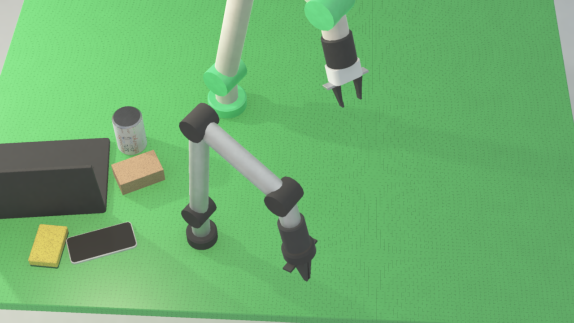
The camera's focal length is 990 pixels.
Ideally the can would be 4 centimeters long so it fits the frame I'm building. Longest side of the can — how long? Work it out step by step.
Depth ≈ 243.8 cm
Endpoints: (124, 106), (134, 154)
Apparent size = √((134 − 124)² + (154 − 106)²) = 49 px
True size = depth × apparent size ÷ focal length = 243.8 × 49 ÷ 990 = 12.1 cm
